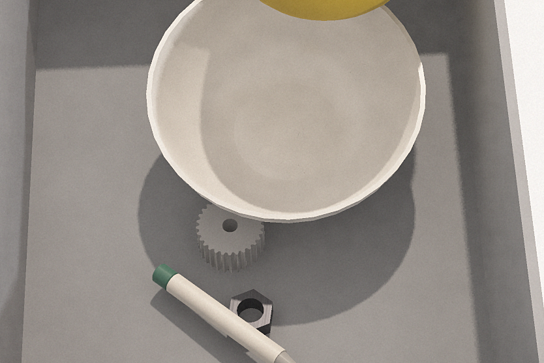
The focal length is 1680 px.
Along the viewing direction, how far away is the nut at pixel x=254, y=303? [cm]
around 104 centimetres

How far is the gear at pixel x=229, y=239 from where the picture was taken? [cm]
around 104.6 centimetres

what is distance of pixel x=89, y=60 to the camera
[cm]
around 114.7 centimetres

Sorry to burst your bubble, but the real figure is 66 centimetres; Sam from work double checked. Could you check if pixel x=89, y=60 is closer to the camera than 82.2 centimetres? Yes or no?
yes

